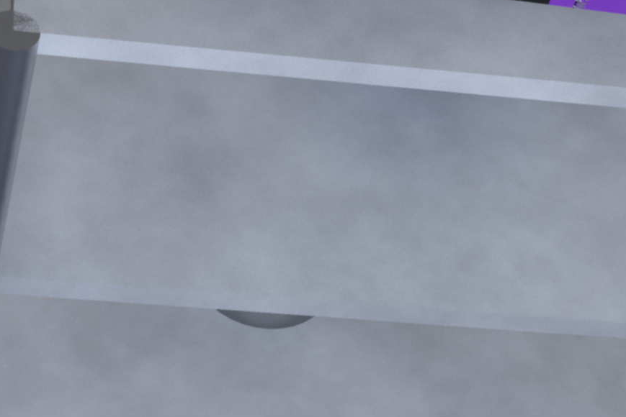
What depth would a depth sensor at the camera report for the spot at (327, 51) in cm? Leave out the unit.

89.6

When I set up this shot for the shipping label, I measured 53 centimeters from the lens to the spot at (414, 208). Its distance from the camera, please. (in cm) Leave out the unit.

53

